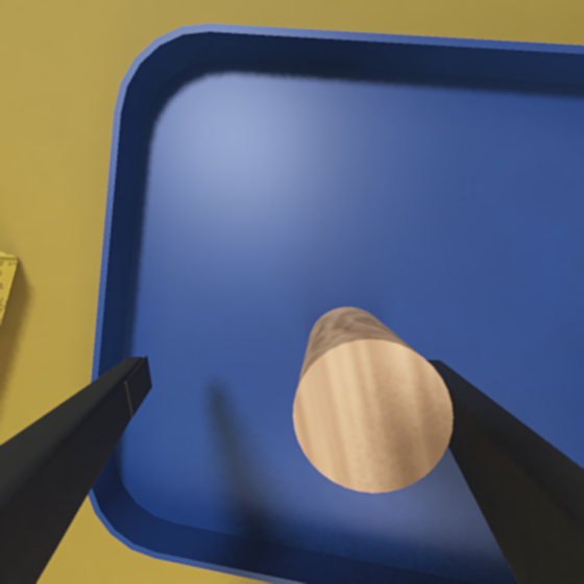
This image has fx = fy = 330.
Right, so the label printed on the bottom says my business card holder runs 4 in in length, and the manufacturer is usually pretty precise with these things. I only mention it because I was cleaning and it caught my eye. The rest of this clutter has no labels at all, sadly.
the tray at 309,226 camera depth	6 in
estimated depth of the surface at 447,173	6 in
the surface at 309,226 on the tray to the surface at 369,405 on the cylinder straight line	4 in
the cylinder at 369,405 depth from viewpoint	3 in
